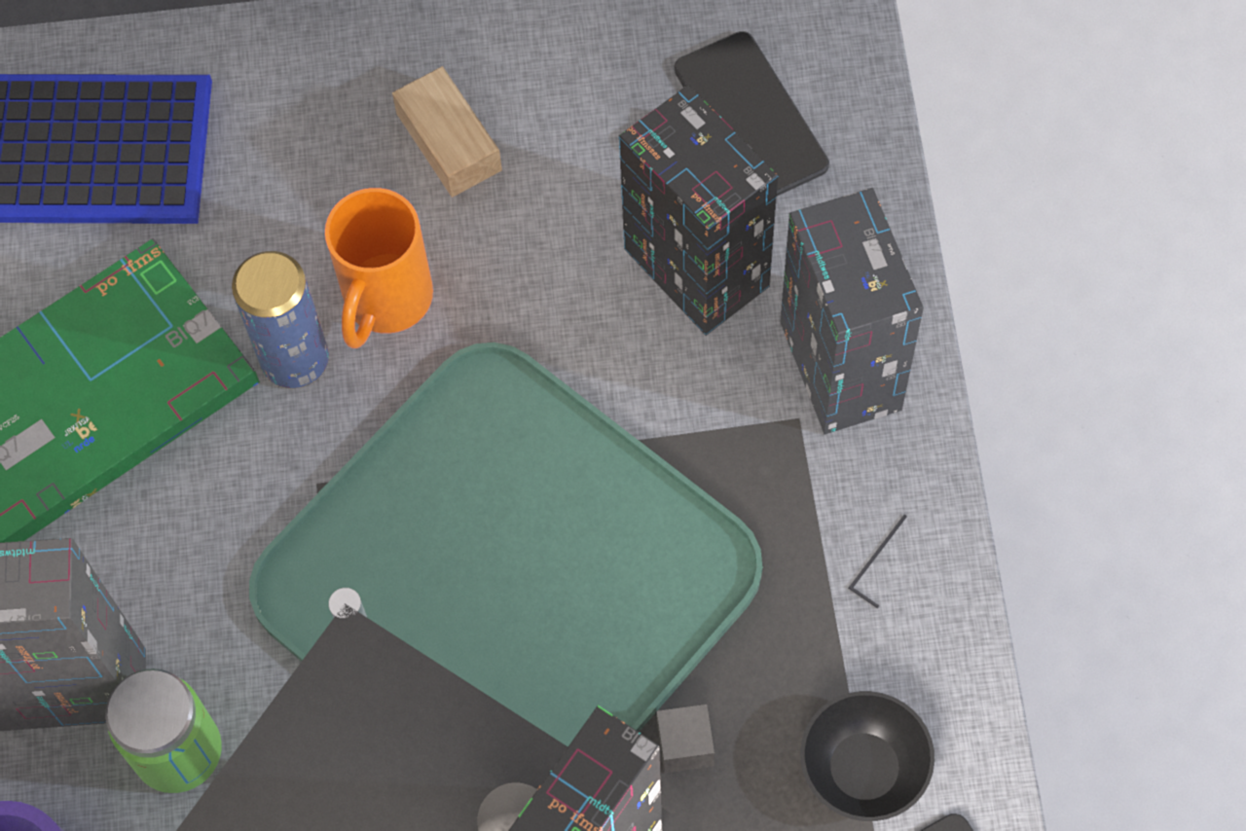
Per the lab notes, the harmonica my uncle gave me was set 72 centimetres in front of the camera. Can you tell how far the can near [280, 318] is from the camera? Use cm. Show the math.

Actual size ≈ 5.0 cm
Endpoints: (248, 330), (314, 308)
Apparent size = √((314 - 248)² + (330 - 308)²) = 70 px
Focal length ≈ 2420 px
Depth = focal length · actual size / apparent size = 2420 · 5.0 / 70 = 172.9 cm
